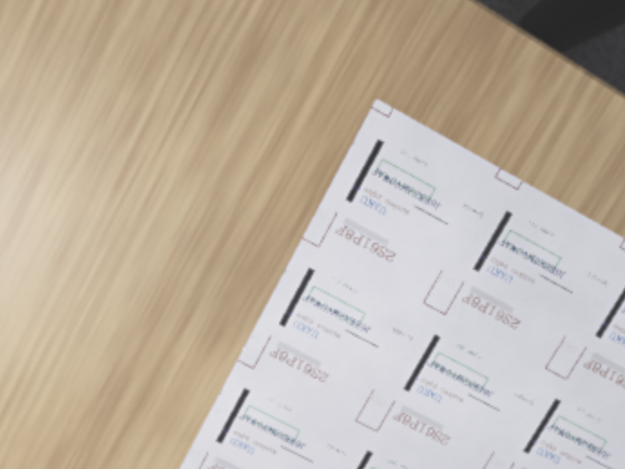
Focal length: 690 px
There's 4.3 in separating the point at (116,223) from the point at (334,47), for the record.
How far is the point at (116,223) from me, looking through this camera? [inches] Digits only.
11.1
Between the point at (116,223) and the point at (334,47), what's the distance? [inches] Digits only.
4.3
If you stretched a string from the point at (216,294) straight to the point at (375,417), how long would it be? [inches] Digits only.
3.3
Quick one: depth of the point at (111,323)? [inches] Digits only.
11.4
